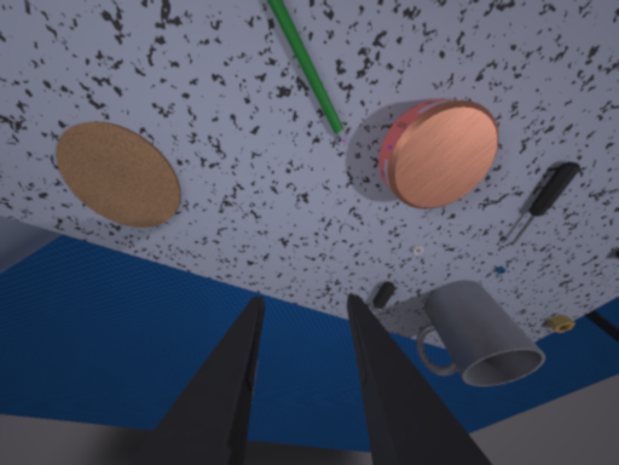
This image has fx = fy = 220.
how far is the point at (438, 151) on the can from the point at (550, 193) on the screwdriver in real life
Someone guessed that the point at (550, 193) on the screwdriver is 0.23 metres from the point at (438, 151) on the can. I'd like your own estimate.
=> Approx. 0.151 metres.
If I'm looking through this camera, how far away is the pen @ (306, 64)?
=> Approx. 0.158 metres.
